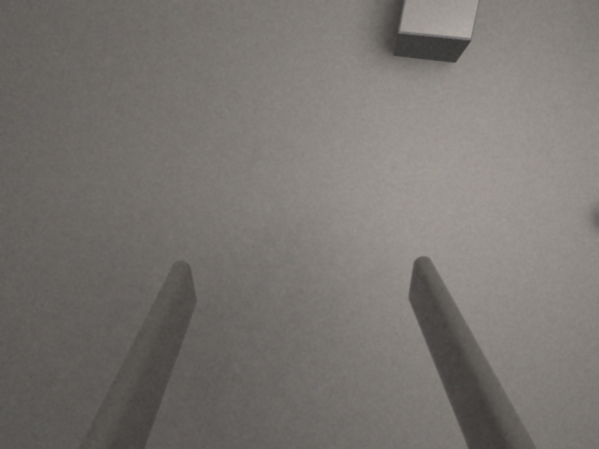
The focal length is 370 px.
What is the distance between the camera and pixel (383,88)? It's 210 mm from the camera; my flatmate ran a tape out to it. 210 mm
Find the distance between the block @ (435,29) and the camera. About 172 mm
